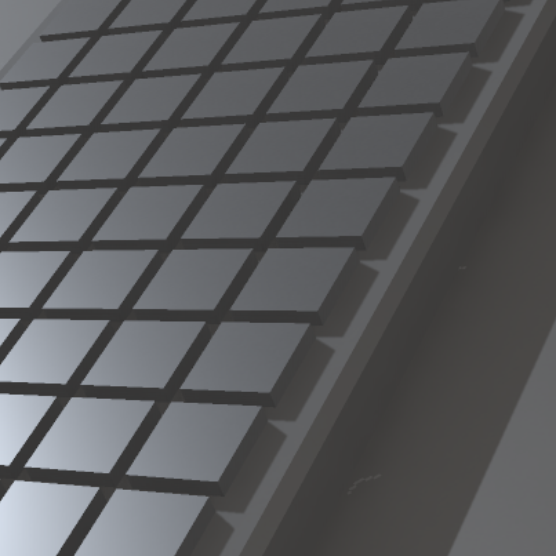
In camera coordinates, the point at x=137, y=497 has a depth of 24 centimeters.
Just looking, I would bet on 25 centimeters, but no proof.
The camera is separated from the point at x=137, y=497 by 24 centimeters.
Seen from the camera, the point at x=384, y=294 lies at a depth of 27 centimeters.
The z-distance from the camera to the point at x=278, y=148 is 31 centimeters.
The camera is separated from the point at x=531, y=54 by 32 centimeters.
